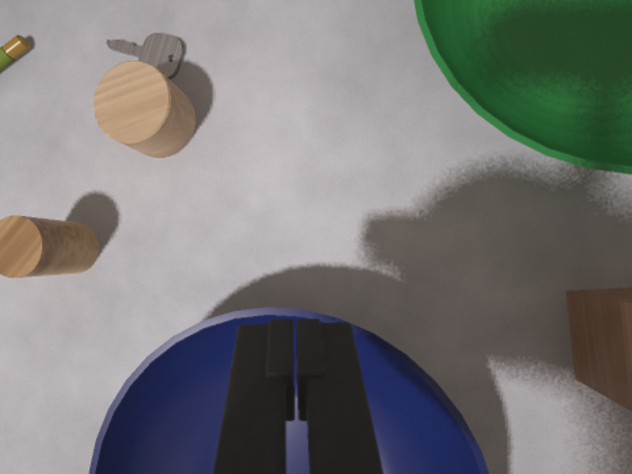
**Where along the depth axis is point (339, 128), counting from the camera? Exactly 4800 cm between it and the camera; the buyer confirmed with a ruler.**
That 4800 cm doesn't fit this picture. I'd estimate 21.6 cm.

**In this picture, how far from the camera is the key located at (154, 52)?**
22.3 cm

